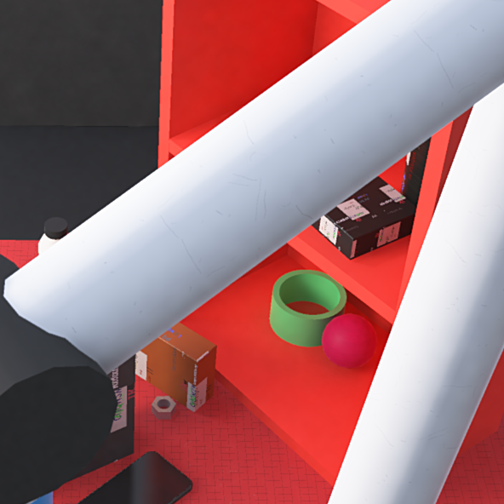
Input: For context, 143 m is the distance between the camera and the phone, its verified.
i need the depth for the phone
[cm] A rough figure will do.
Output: 143 m can't be right. It looks like about 143cm.
